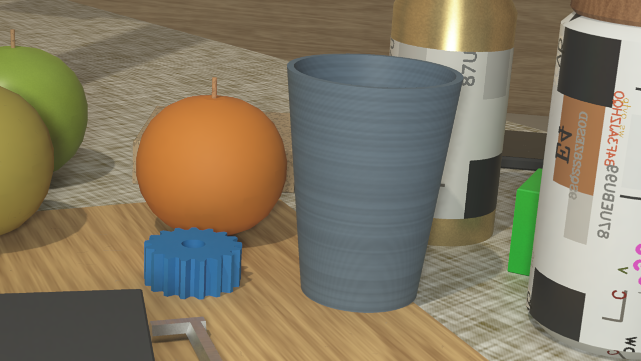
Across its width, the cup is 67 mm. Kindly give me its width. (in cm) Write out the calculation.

True size ≈ 6.7 cm (your figure)
There's nothing to calculate: the width is 6.7 cm.
